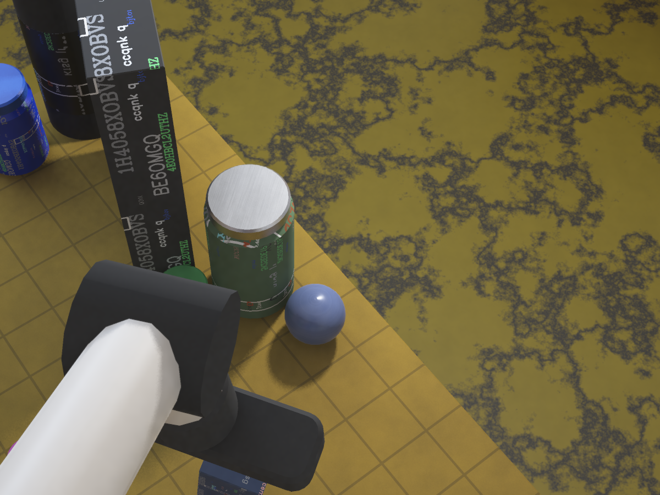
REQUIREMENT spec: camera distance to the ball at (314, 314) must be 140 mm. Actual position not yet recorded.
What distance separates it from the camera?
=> 883 mm
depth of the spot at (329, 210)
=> 1878 mm
